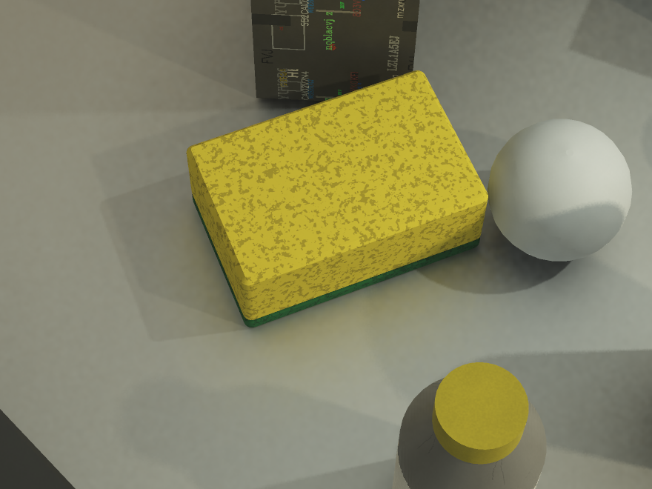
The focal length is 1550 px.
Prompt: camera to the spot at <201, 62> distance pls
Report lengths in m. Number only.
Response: 0.682

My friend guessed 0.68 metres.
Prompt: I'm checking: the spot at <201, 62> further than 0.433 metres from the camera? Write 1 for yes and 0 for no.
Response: 1

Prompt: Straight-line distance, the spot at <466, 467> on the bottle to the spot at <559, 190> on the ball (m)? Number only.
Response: 0.135

